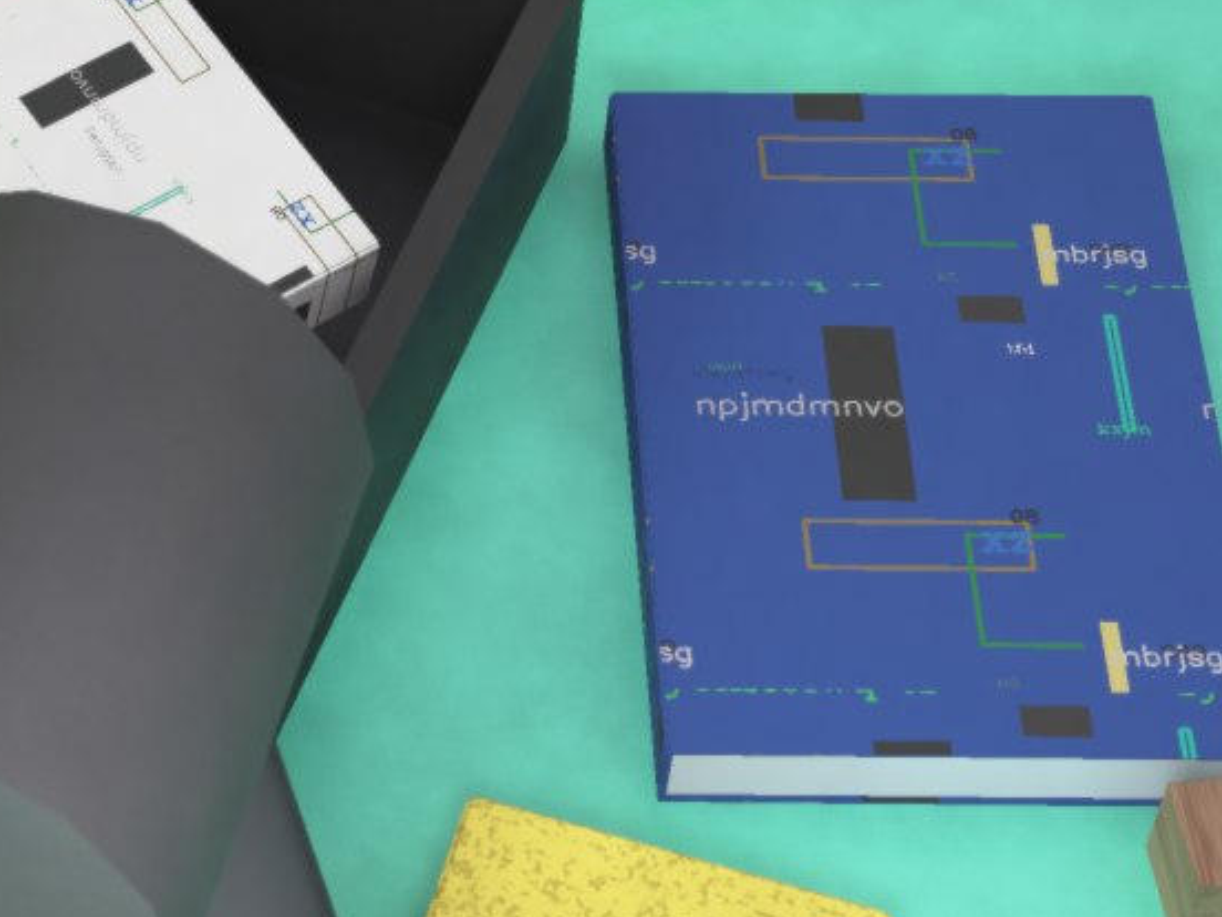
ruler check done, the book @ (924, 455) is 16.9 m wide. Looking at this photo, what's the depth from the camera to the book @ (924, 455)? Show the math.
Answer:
16.9 m can't be right, so I'll go by the picture.
True span ~ 16.9 cm
Edge pixels: (632, 469), (1216, 421)
Apparent span = sqrt((1216 - 632)**2 + (469 - 421)**2) = 586 px
Focal length ~ 4050 px
Distance from the camera = focal length * true span / apparent span = 4050 * 16.9 / 586 = 116.8 cm
